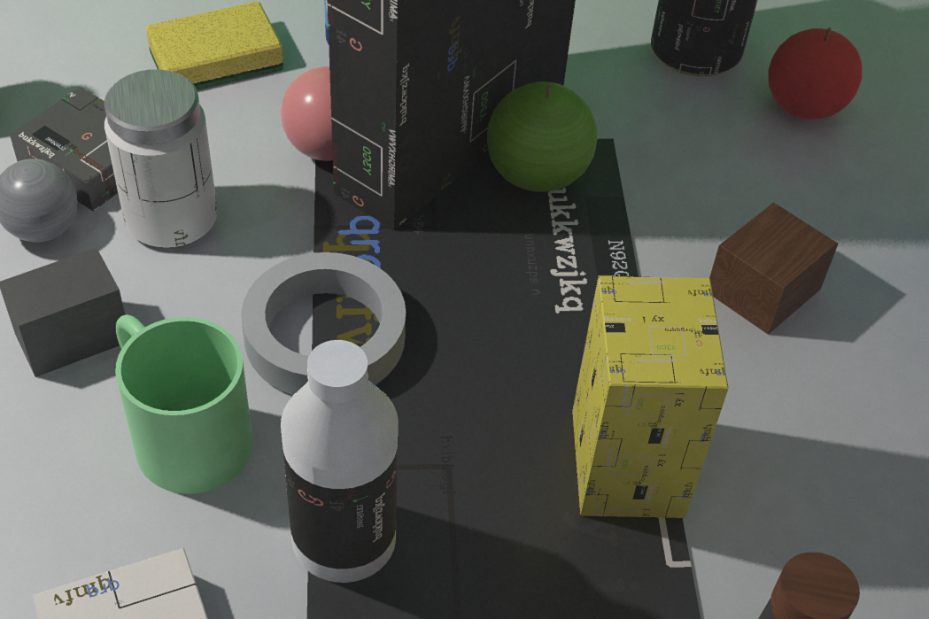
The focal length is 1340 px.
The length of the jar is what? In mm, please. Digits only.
120
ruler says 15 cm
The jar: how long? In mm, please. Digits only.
150
